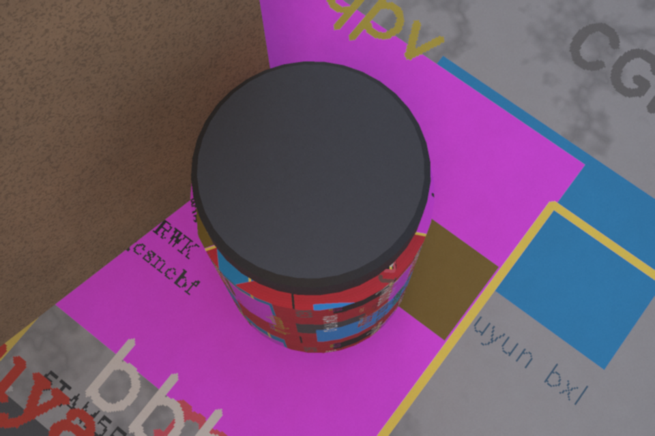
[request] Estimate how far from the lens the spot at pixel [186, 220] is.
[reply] 36.3 centimetres
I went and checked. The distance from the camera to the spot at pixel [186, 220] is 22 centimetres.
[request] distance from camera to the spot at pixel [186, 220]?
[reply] 22 centimetres
